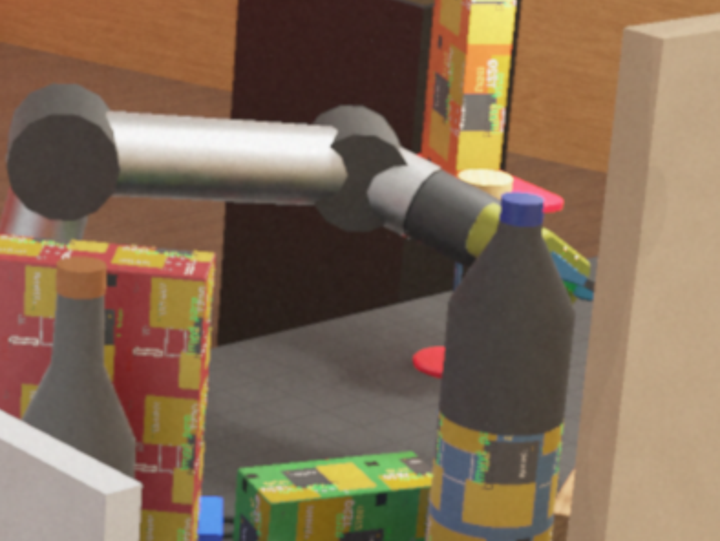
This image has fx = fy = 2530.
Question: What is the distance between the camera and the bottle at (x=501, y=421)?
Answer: About 1.71 metres

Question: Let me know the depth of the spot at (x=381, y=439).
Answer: About 2.11 metres

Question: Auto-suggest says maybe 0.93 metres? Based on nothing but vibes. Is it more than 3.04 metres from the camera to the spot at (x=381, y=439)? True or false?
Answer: False

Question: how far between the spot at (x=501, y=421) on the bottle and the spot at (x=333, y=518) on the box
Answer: About 0.17 metres

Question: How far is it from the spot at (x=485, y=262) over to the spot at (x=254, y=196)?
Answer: About 0.33 metres

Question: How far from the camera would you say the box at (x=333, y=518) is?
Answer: About 1.81 metres

